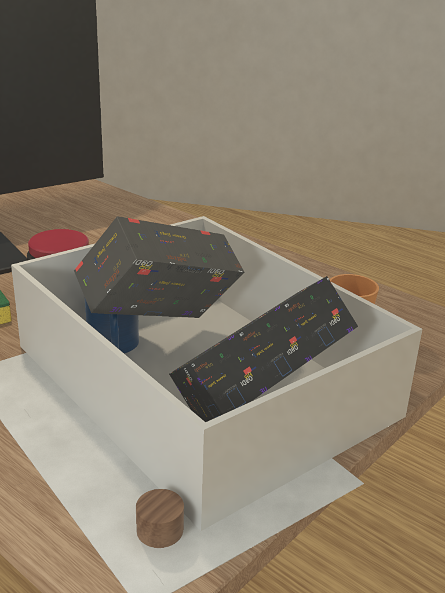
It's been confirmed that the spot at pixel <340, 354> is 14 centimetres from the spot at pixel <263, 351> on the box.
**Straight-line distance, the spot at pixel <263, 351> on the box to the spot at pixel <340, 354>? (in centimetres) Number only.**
14

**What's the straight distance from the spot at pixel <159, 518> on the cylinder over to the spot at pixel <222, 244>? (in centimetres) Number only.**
28.2

